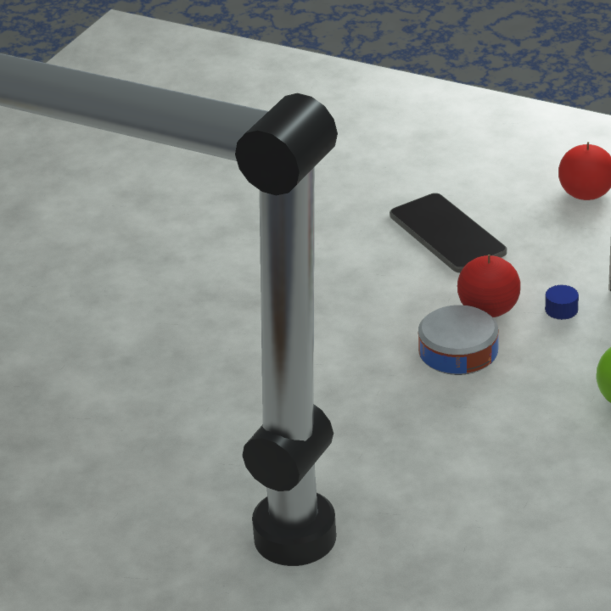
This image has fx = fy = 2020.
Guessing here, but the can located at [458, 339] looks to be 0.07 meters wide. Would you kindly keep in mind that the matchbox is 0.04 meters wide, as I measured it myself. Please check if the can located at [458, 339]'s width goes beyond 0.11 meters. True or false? false
